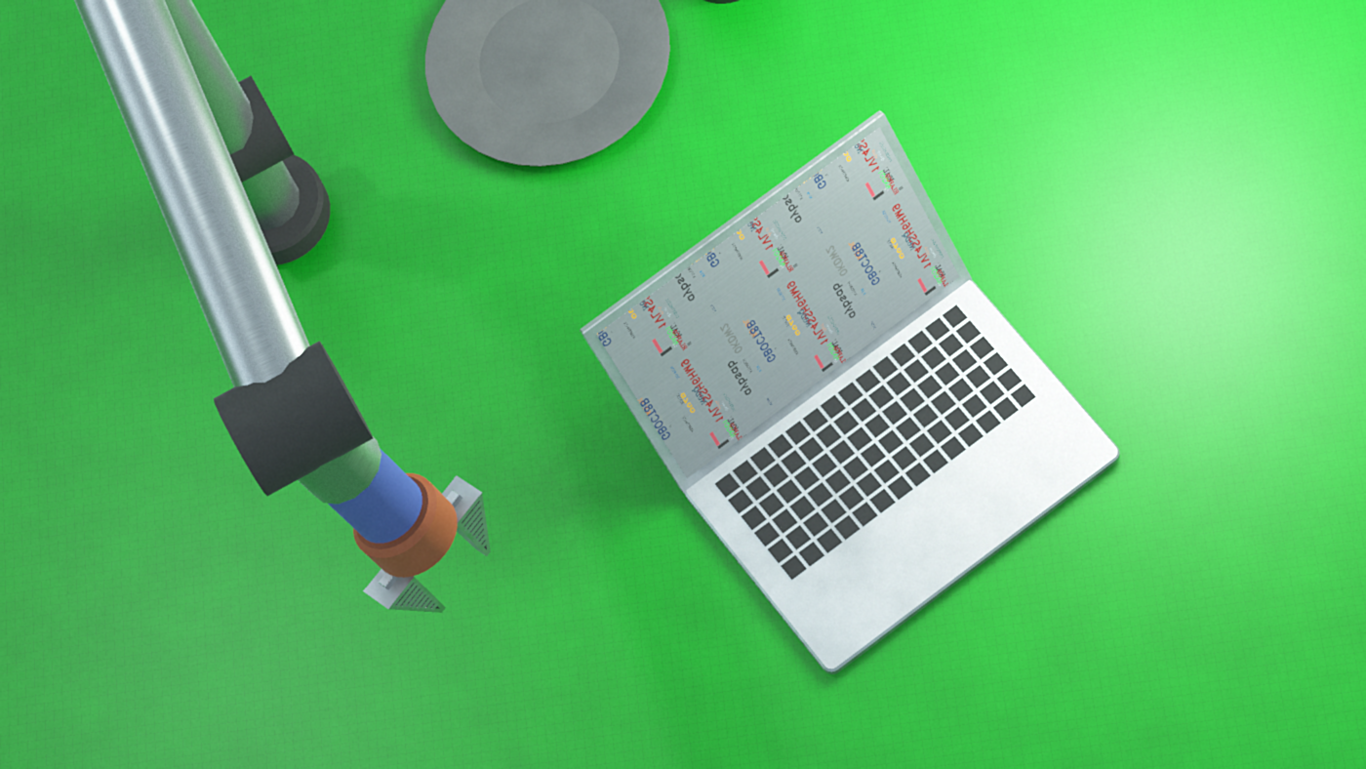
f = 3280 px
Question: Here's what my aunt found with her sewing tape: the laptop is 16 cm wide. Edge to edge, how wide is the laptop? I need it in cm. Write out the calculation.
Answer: True size = 16.0 cm (given)
So the width is 16.0 cm.
